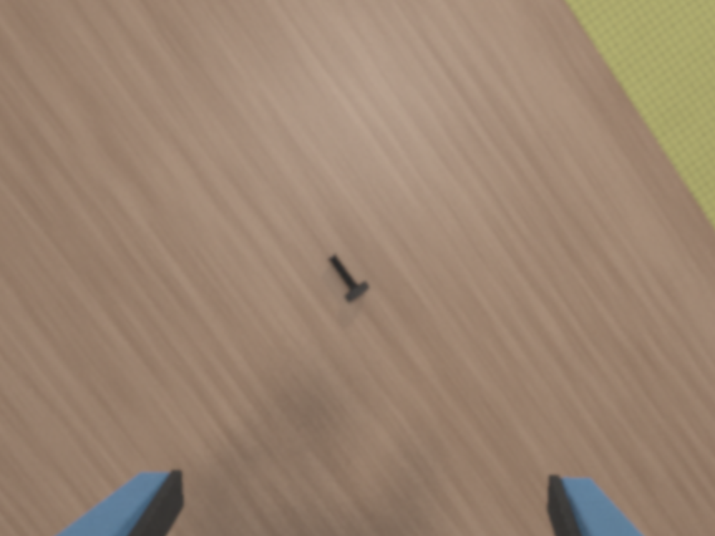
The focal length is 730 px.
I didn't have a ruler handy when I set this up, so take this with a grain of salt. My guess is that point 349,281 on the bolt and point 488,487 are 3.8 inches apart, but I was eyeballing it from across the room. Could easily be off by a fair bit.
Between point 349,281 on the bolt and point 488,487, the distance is 5.6 inches.
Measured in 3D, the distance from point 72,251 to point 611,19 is 45.3 inches.
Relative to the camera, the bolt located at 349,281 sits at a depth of 15.4 inches.
